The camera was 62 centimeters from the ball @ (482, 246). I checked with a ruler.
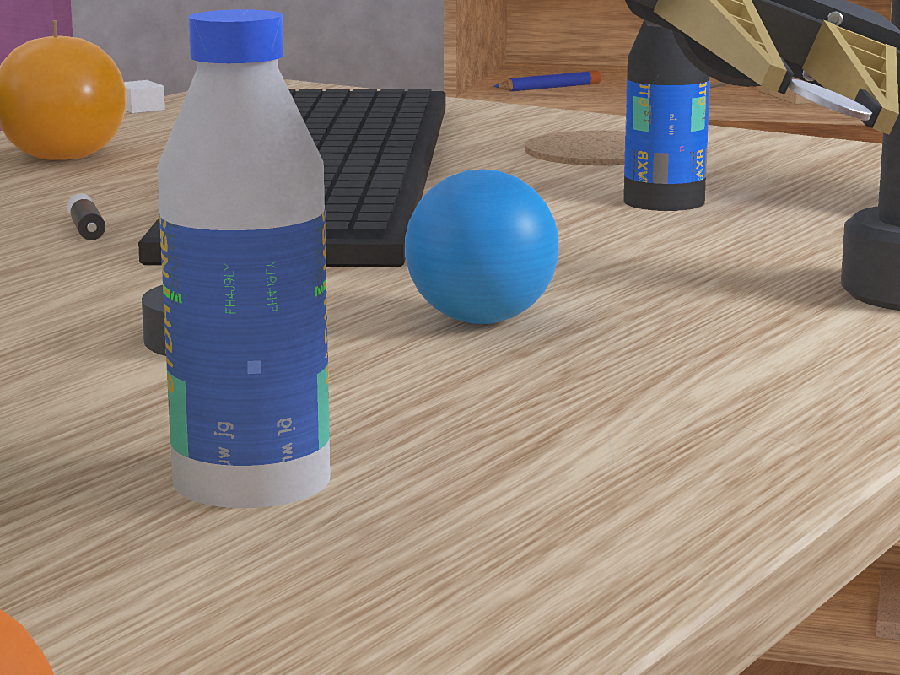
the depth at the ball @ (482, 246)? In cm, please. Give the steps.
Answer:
Depth ≈ 62.0 cm (as stated)
Answer: 62.0 cm
